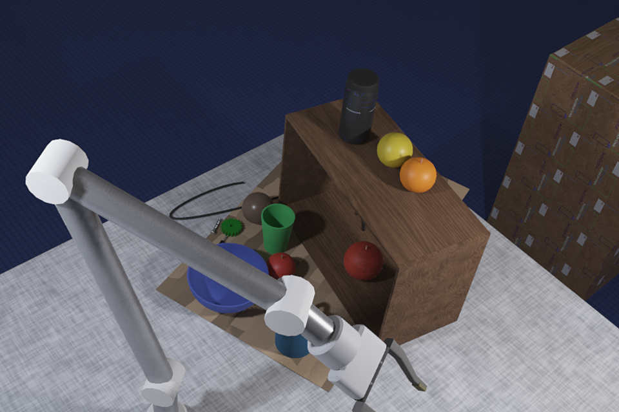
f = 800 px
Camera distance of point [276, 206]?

1.67 meters

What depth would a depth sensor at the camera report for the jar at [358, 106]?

1.47 meters

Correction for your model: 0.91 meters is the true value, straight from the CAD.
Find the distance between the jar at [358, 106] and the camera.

0.91 meters

